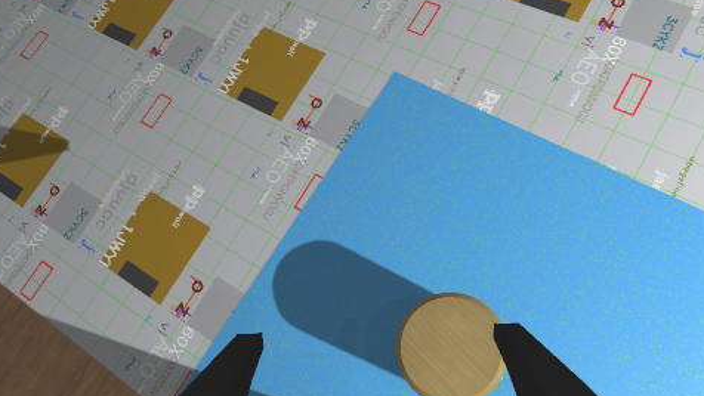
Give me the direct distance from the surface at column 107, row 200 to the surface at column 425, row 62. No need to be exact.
approximately 37 cm
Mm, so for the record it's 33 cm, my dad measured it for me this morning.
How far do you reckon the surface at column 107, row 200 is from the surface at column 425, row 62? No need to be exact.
33 cm
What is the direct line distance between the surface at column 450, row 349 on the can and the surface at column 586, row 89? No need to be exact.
approximately 26 cm
